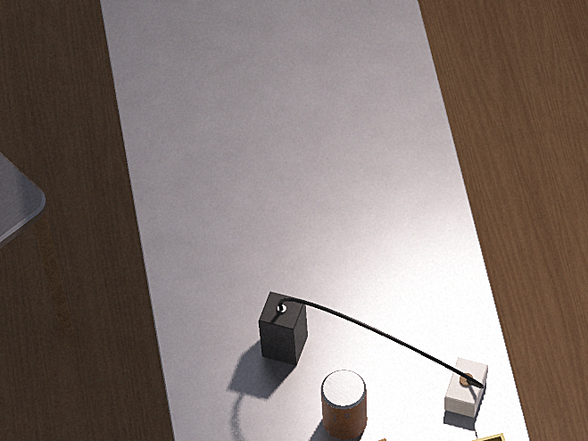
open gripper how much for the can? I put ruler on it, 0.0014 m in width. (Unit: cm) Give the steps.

0.0014 m can't be right, so I'll go by the picture.
Distance from the camera ≈ 365.5 cm
Edge pixels: (322, 405), (365, 403)
Size in pixels = sqrt((365 - 322)^2 + (405 - 403)^2) = 43 px
Focal length ≈ 2260 px
Physical size = distance from the camera * size in pixels / focal length = 365.5 * 43 / 2260 = 7.0 cm
